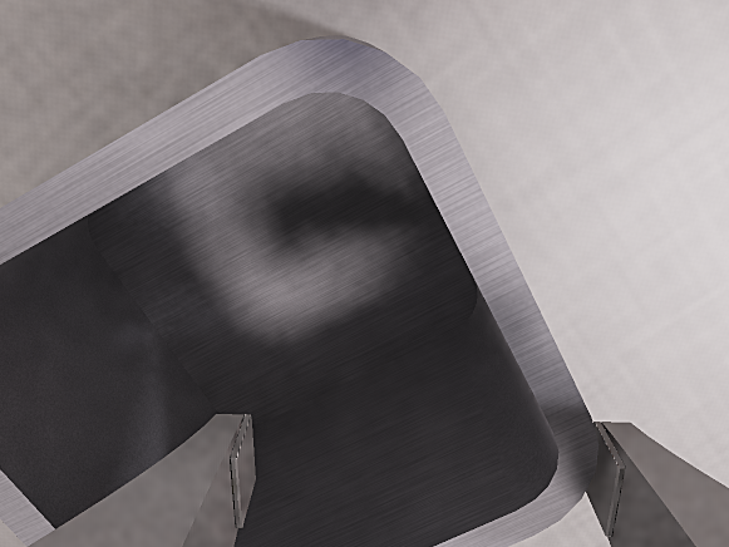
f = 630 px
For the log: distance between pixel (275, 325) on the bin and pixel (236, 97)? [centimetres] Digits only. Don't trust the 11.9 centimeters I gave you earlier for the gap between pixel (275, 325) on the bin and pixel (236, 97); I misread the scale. 11.2
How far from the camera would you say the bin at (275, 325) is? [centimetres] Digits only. 19.9
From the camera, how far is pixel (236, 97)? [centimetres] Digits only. 9.6
